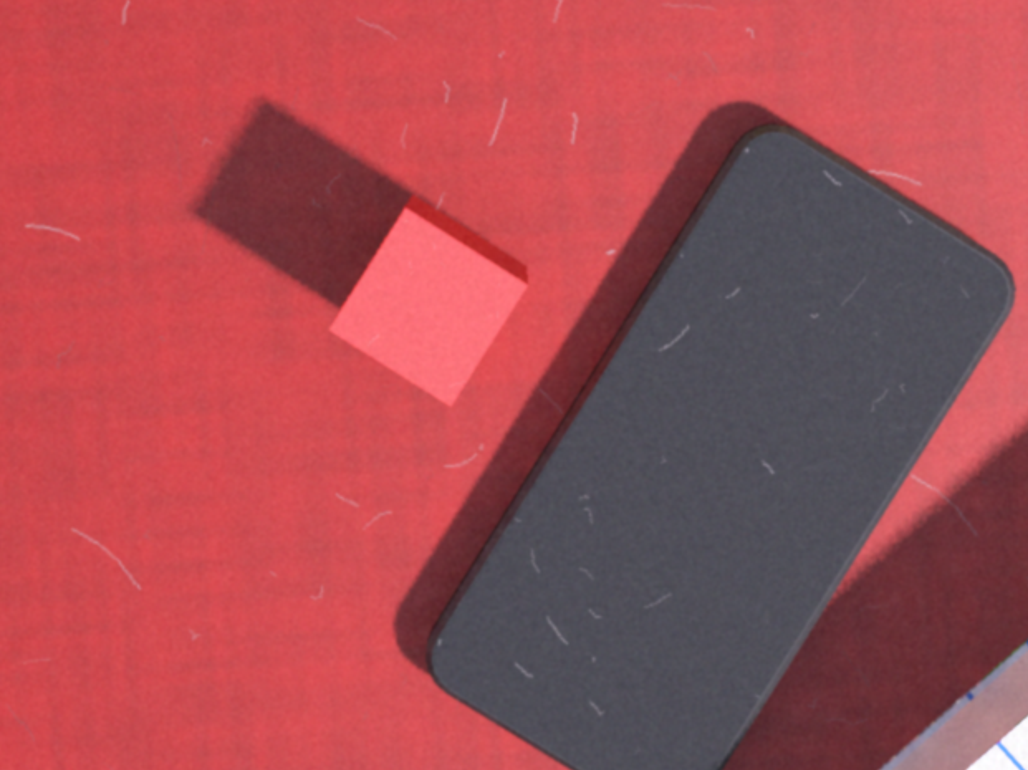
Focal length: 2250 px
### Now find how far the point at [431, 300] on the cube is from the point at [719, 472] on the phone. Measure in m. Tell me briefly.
Somewhere around 0.076 meters.

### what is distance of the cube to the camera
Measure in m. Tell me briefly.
The cube sits about 0.457 meters away.

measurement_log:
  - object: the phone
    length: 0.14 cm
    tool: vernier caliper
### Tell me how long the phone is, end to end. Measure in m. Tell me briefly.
0.14 cm can't be right. It looks like about 0.142 meters.

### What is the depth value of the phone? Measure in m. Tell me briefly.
Roughly 0.479 meters from the viewpoint.

